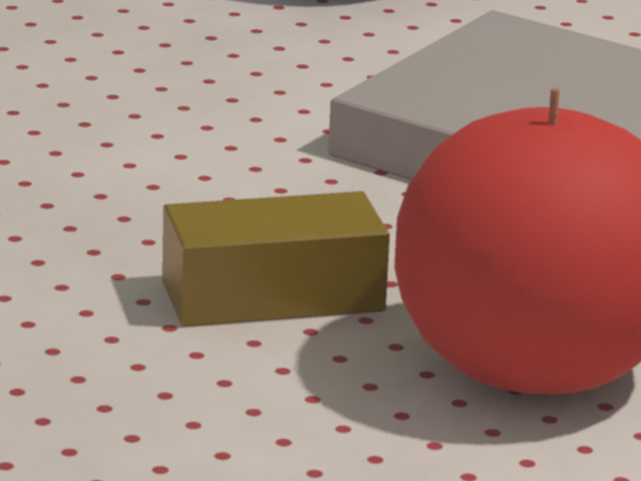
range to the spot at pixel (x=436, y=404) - 814 millimetres
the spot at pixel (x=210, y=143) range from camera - 971 millimetres
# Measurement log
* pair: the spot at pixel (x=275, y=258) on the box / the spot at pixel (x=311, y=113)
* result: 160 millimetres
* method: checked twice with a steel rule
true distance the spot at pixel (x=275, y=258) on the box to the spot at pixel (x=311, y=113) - 160 millimetres
